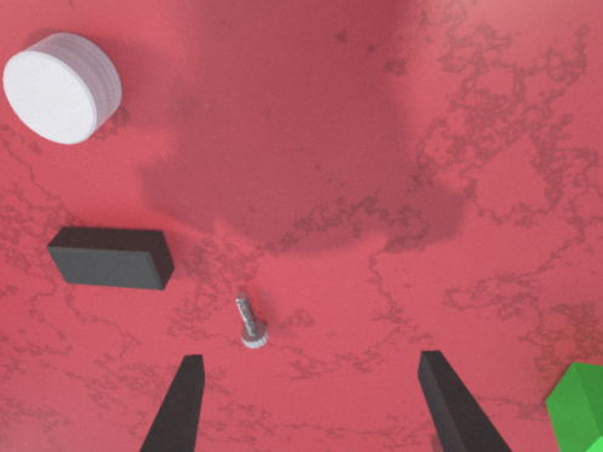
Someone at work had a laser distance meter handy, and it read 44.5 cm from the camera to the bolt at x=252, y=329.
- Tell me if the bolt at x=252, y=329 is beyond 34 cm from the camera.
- Yep
